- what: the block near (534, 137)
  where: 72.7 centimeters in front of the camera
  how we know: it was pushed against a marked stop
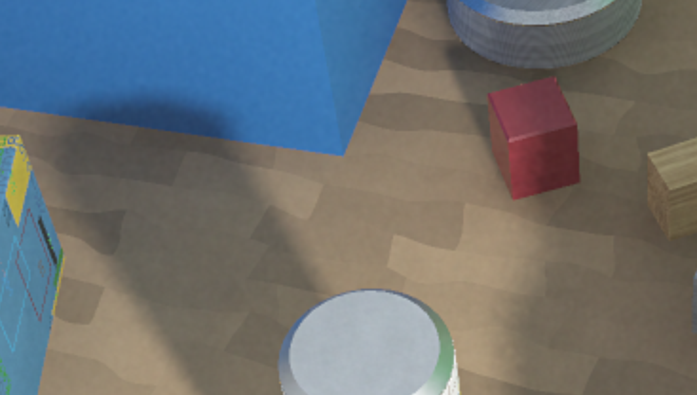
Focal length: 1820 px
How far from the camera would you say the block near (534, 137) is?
72.7 centimeters.
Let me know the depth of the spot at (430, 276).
73.2 centimeters.
